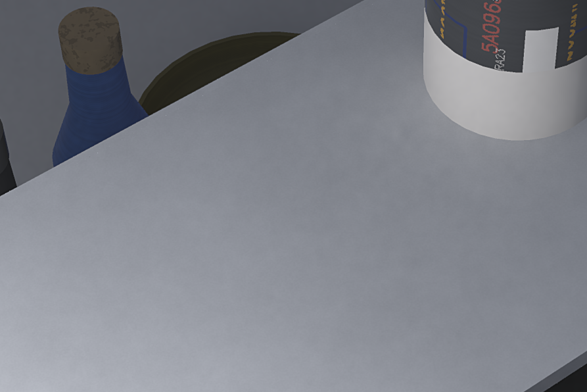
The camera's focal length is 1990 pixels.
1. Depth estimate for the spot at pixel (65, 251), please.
77 centimeters
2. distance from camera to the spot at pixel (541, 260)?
75.9 centimeters
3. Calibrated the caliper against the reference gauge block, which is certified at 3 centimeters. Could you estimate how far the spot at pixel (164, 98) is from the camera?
120.7 centimeters
